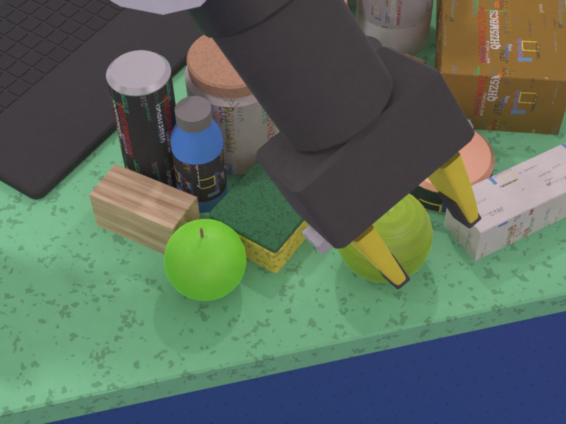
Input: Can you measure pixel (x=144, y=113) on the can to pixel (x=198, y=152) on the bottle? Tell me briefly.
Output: The distance is about 2.2 inches.
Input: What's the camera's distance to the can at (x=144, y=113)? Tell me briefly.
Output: It's 32.7 inches away.
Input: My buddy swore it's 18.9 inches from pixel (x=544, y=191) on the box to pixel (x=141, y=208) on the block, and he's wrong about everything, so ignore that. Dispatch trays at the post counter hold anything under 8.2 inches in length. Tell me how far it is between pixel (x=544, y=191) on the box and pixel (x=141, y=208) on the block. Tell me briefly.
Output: My estimate is 13.4 inches.
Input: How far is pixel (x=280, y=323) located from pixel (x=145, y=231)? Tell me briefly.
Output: Roughly 5.6 inches.
